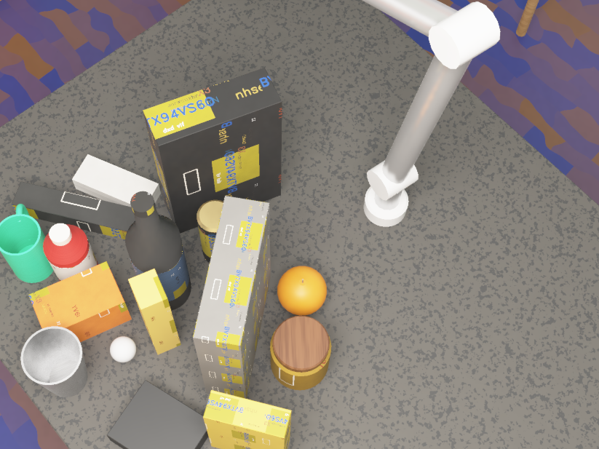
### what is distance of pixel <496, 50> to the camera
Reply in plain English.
Seen from the camera, pixel <496, 50> lies at a depth of 2.615 meters.

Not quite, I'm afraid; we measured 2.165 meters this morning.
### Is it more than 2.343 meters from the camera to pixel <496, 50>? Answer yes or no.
no

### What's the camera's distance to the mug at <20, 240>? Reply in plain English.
In camera coordinates, the mug at <20, 240> has a depth of 1.21 meters.

